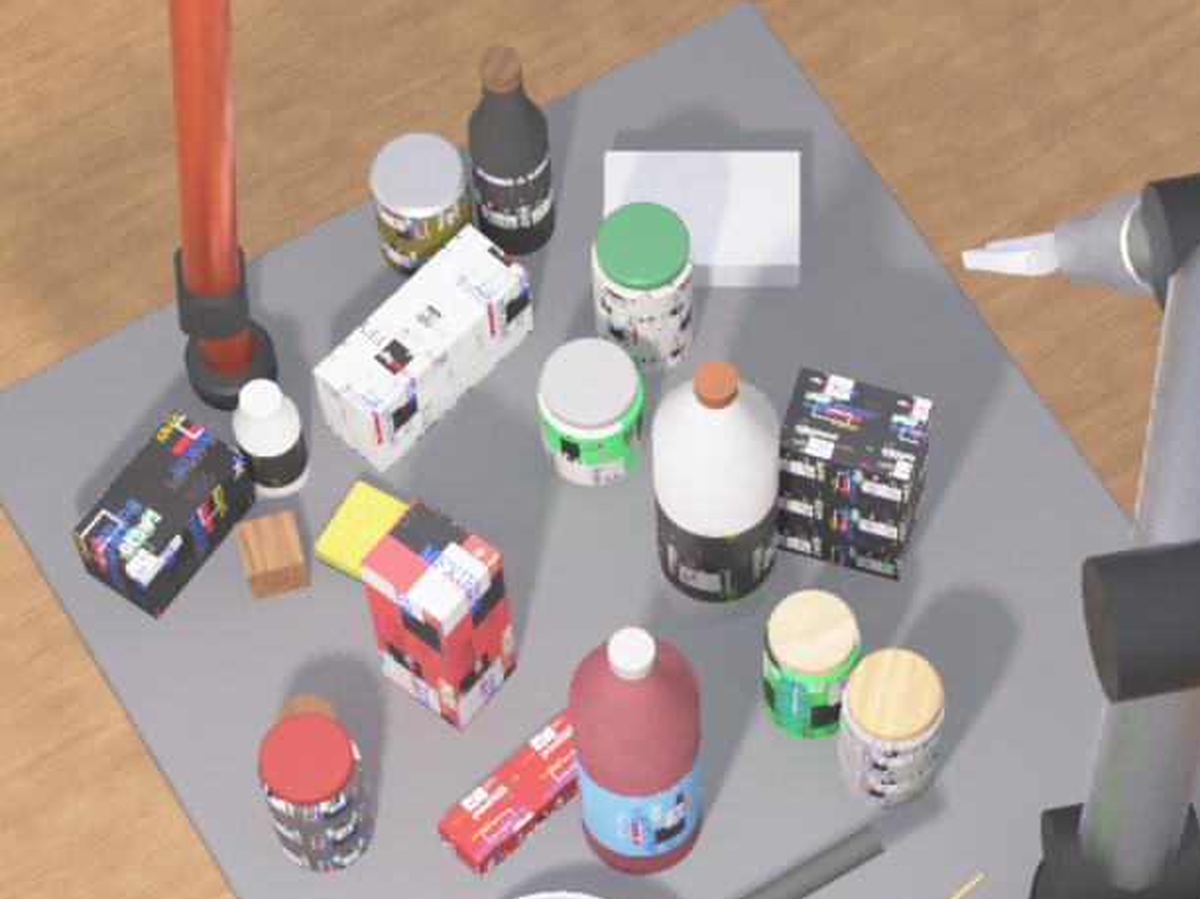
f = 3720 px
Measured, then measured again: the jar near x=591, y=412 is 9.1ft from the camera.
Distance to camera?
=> 9.1ft
